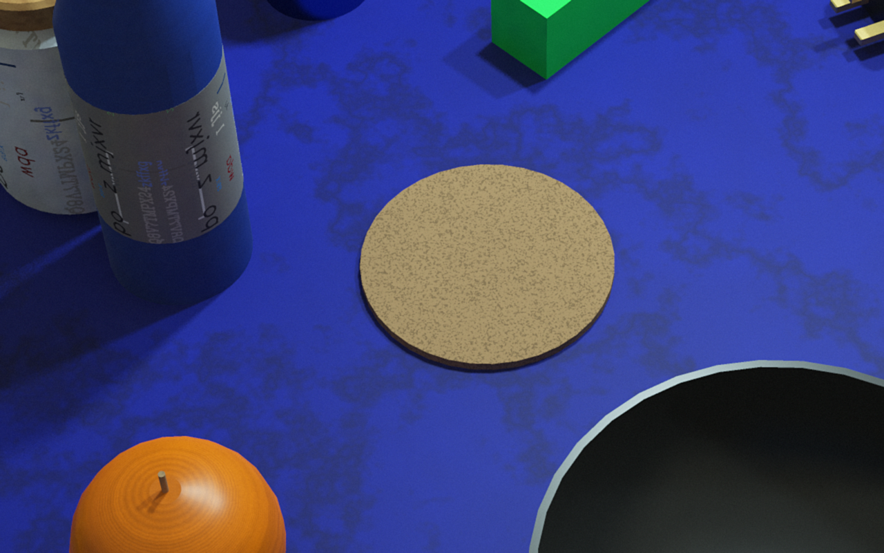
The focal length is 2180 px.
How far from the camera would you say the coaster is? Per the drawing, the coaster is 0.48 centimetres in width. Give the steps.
0.48 centimetres can't be right, so I'll go by the picture.
Real size: about 10.4 cm
Edge pixels: (360, 267), (614, 267)
Size in pixels = 614 - 360 = 254 px
Distance = focal length * real size / size in pixels = 2180 * 10.4 / 254 = 89.3 cm
